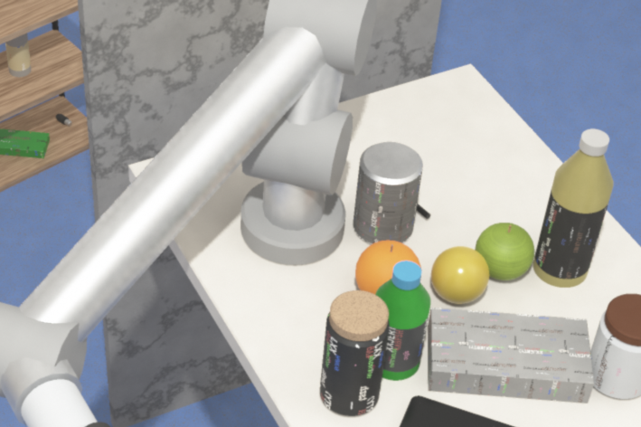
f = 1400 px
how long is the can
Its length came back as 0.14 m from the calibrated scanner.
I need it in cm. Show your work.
Physical size = 14.0 cm (given)
There's nothing to calculate: the length is 14.0 cm.
